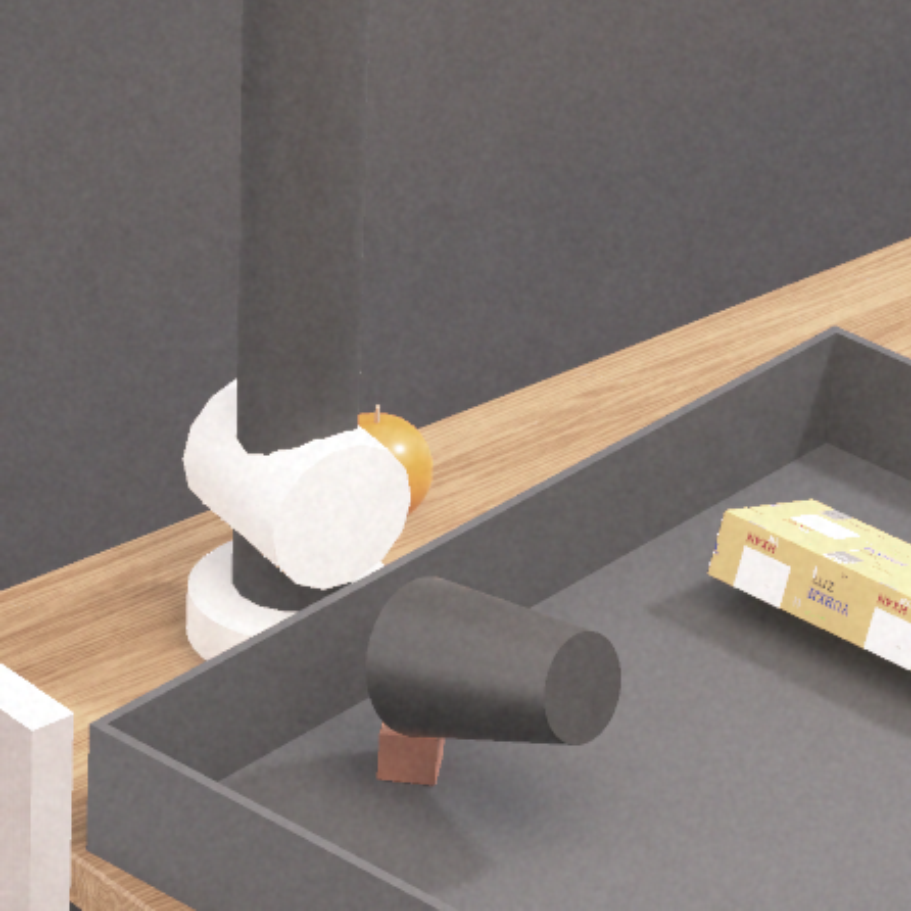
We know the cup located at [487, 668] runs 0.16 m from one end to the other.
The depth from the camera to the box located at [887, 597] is 3.81 m.
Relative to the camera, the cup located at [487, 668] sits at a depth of 3.58 m.
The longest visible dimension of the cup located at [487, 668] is 0.16 m.
